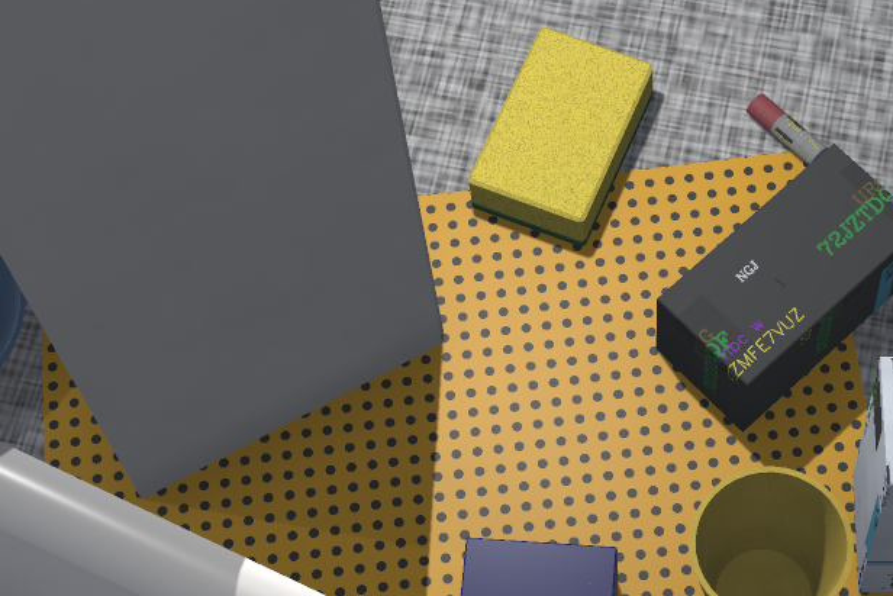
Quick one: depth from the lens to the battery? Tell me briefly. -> 1.33 meters or so.
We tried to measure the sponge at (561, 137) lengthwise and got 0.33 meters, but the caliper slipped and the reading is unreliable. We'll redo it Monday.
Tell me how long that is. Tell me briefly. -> 0.11 meters, roughly.
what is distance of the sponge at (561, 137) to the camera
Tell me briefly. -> It's 1.31 meters away.
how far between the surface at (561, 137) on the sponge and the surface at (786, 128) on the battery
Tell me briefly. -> Approximately 0.13 meters.
